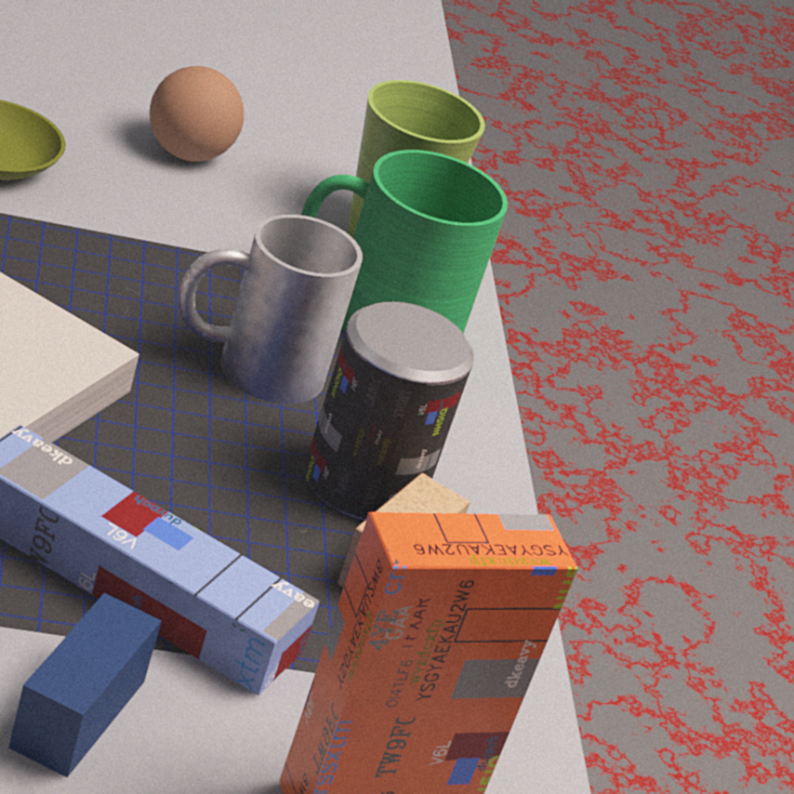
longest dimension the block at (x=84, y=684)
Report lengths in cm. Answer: 9 centimeters
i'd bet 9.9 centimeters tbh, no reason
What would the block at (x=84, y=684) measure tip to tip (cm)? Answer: 9 centimeters
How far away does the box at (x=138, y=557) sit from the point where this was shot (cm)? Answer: 107.7 centimeters
